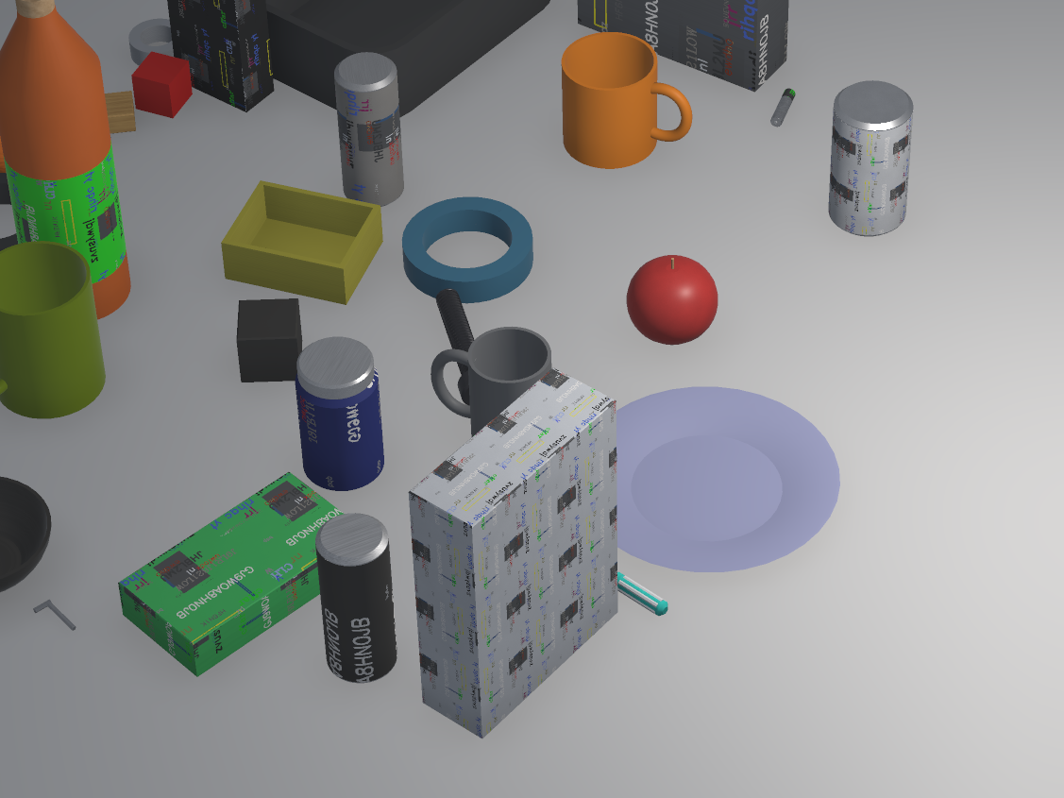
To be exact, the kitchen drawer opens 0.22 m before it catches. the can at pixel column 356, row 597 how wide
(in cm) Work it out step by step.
Distance ≈ 243.7 cm
Edges: (321, 600), (392, 594)
Size in the image = √((392 − 321)² + (600 − 594)²) = 71 px
Focal length ≈ 3350 px
True size = distance × size in the image ÷ focal length = 243.7 × 71 ÷ 3350 = 5.2 cm
